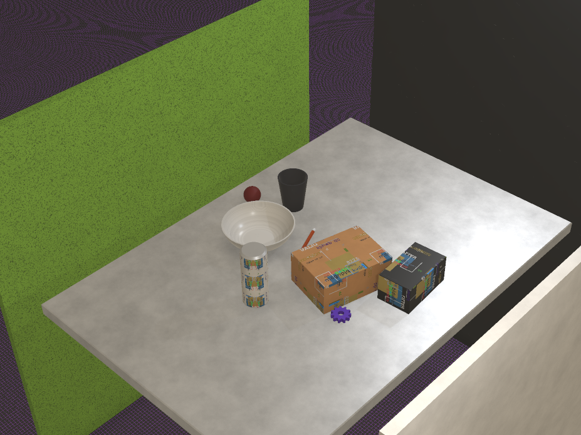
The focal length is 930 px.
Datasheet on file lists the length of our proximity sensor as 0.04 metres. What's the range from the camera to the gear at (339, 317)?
1.81 metres.
